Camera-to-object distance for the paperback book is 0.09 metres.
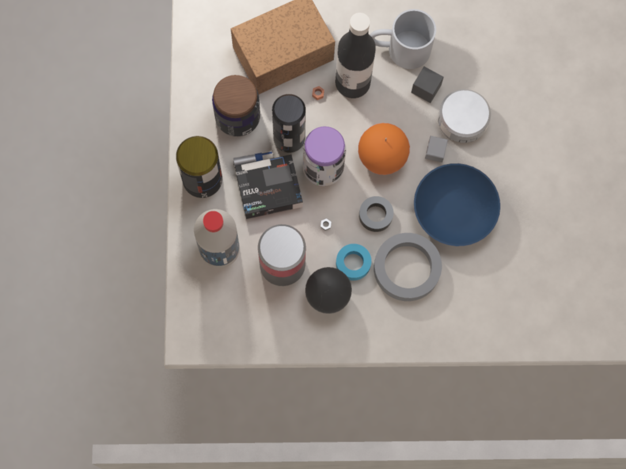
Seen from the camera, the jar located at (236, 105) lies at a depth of 1.92 metres.
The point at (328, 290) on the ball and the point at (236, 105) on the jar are 0.33 metres apart.
